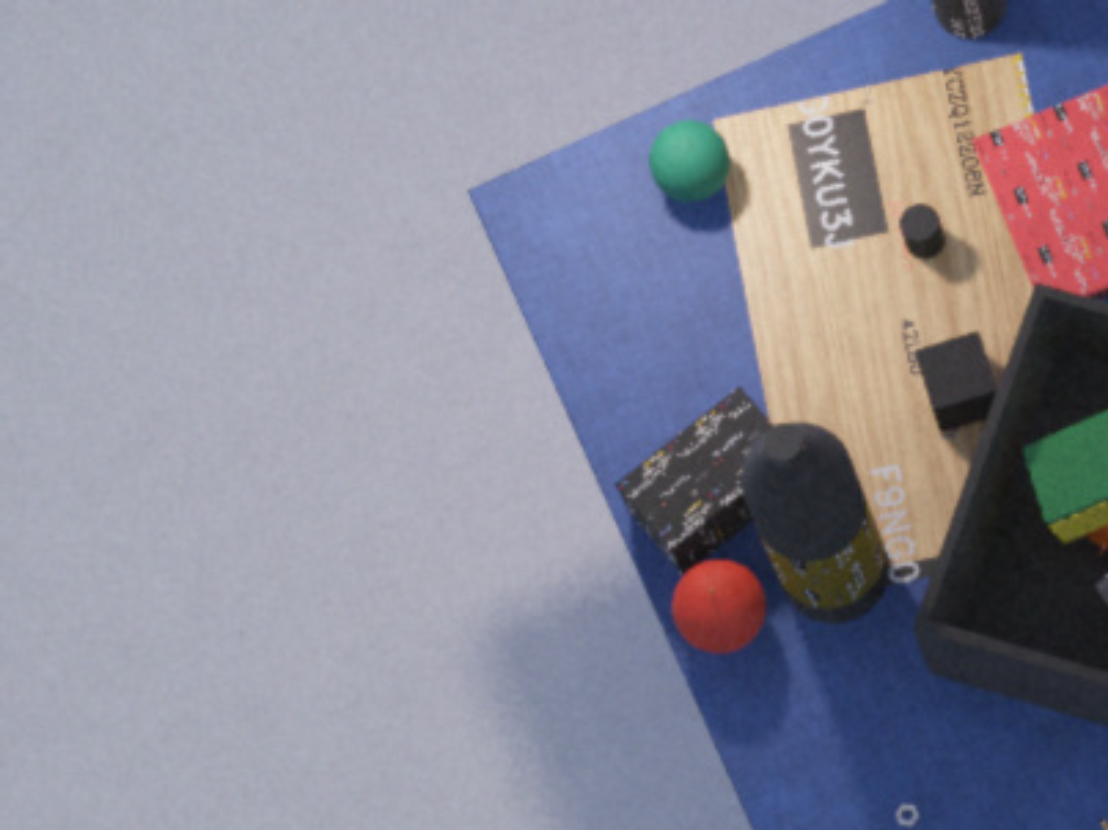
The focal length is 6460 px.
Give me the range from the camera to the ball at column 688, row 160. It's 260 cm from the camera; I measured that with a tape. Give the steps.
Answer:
Distance from the camera = 260.0 cm (from the question)
So the depth is 260.0 cm.
